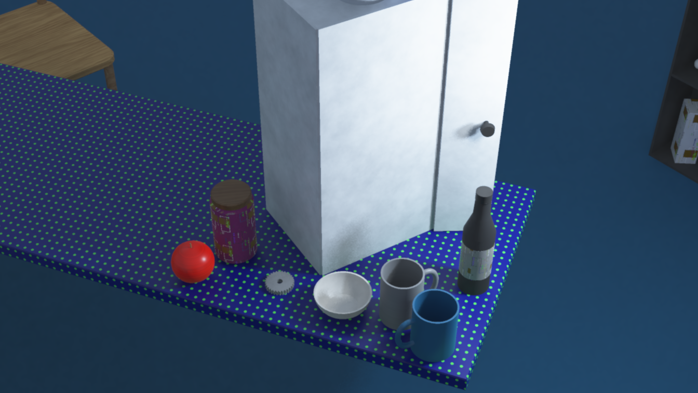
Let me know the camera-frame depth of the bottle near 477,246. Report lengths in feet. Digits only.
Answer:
6
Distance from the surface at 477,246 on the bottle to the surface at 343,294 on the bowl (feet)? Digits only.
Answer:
0.9
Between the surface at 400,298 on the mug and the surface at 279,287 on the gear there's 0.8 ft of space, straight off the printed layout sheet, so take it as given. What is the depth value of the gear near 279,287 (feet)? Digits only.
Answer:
6.1
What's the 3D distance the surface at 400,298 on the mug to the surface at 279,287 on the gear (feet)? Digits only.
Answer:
0.8
